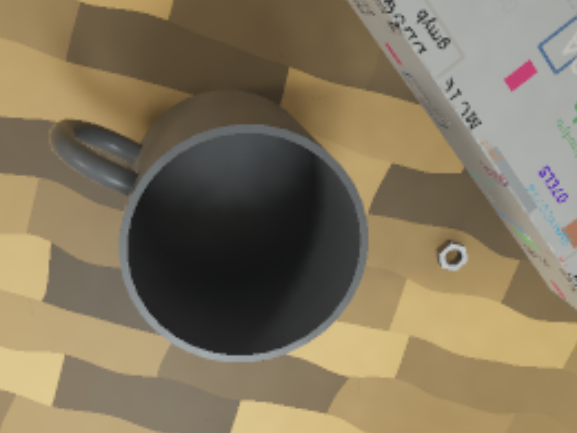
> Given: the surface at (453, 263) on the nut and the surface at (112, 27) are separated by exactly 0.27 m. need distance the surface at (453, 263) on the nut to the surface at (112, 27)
You said it's 0.27 m.
